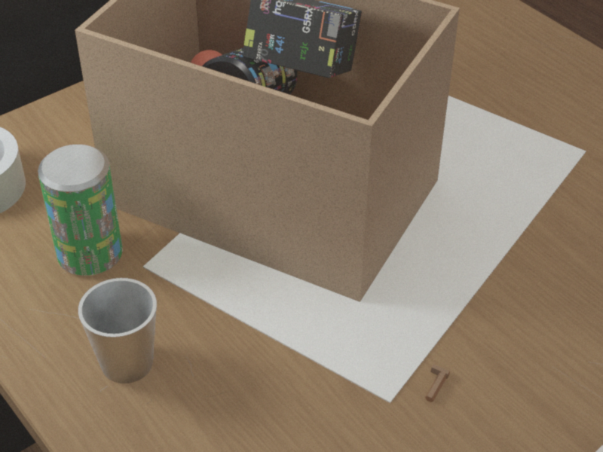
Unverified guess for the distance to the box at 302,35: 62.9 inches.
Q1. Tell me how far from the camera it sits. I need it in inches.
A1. About 39.4 inches.

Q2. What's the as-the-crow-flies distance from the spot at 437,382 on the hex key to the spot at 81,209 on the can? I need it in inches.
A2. Roughly 14.4 inches in a straight line.

